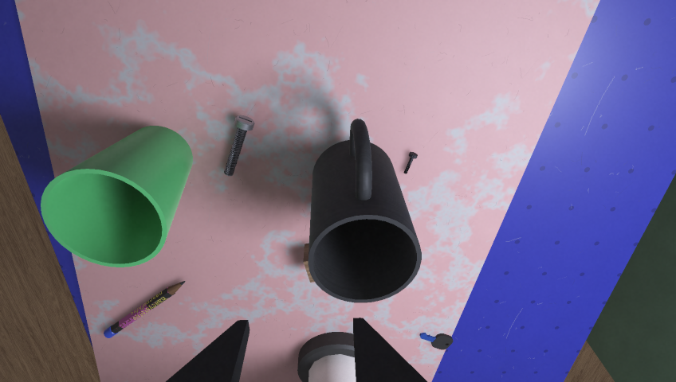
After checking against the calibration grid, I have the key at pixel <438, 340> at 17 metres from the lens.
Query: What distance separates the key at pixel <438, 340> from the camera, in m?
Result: It looks closer to 0.456 metres, so I'd double-check that 17 metres.
